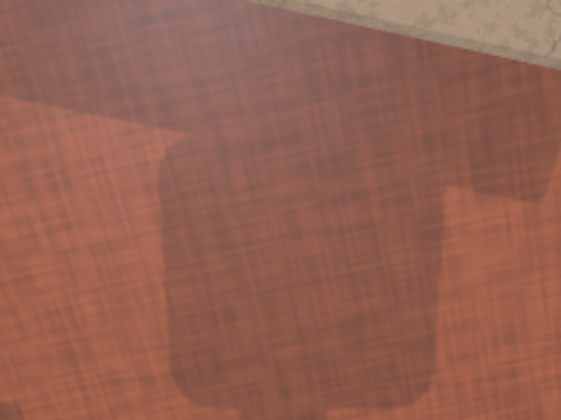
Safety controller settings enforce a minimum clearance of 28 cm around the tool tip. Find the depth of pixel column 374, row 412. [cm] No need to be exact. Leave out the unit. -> 16
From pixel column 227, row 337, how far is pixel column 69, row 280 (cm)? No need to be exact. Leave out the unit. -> 3
